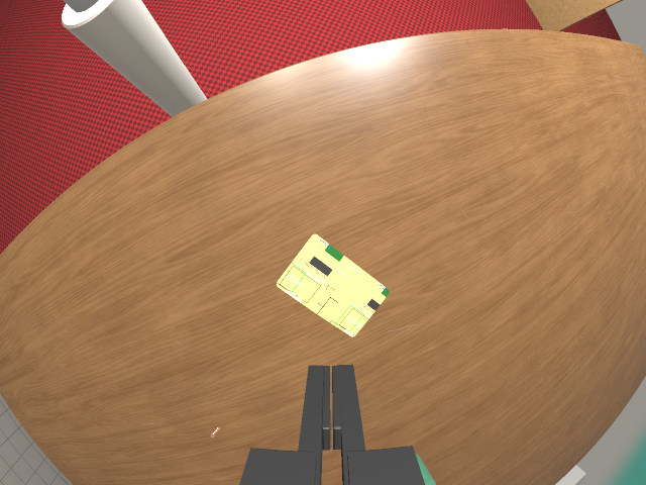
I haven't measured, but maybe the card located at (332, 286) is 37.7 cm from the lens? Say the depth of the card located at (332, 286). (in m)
approx. 0.235 meters
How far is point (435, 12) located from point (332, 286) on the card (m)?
approx. 1.595 meters
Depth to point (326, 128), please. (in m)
approx. 0.22 meters
